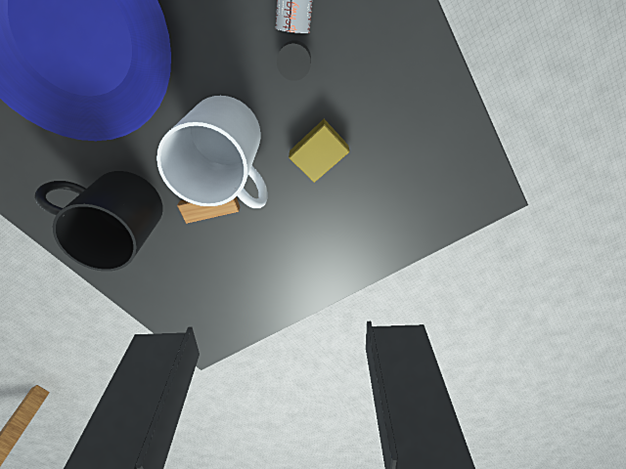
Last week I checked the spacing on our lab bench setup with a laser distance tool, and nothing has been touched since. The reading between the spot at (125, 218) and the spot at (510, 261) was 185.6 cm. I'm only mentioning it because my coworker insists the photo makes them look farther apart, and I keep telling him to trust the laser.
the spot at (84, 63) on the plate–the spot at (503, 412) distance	295.9 cm
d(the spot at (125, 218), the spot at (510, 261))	185.6 cm
